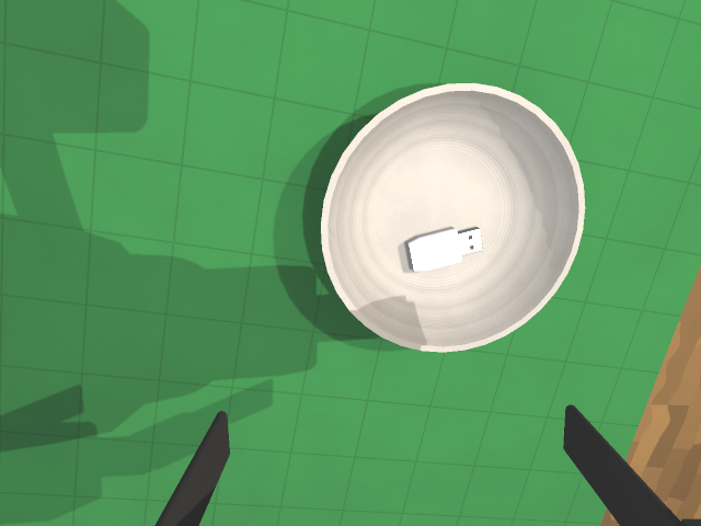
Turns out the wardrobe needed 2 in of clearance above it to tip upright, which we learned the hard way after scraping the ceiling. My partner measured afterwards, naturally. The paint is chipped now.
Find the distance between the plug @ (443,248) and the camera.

10 in

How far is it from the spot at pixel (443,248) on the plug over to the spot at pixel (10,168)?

8 in

